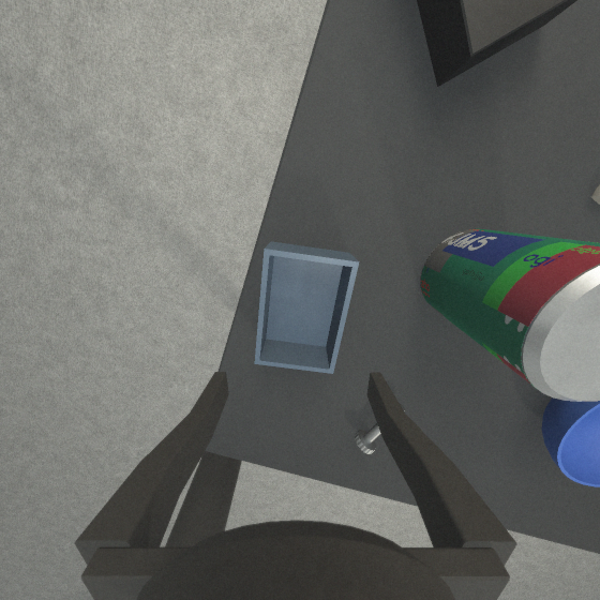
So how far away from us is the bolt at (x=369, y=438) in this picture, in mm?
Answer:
253
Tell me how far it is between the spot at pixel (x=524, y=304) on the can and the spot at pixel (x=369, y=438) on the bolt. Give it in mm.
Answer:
208
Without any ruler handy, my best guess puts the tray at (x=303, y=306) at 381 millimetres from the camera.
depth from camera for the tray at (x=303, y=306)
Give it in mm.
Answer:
213
